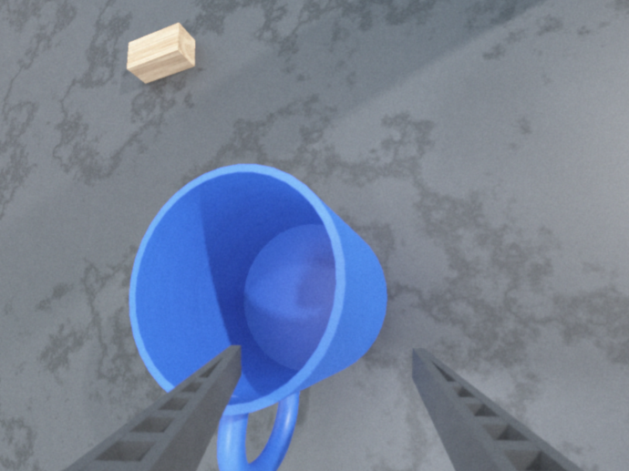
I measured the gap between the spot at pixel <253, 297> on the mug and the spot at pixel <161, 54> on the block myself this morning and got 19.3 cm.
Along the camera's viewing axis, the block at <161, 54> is 26.2 cm out.
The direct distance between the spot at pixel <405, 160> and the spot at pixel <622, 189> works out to 9.9 cm.
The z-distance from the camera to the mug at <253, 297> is 20.9 cm.
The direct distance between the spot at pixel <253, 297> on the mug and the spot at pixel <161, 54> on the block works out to 19.3 cm.
